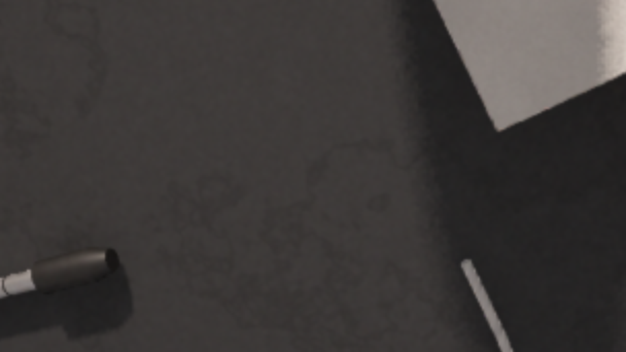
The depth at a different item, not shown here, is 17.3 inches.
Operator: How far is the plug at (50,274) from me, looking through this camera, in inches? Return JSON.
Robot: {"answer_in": 9.7}
